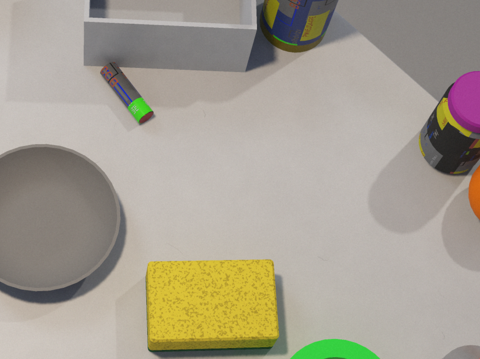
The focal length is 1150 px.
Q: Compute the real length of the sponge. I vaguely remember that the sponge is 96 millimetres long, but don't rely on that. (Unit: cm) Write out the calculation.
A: Distance ≈ 102.2 cm
Edge pixels: (146, 306), (276, 303)
Size in pixels = √((276 − 146)² + (306 − 303)²) = 130 px
True size = distance × size in pixels ÷ focal length = 102.2 × 130 ÷ 1150 = 11.6 cm
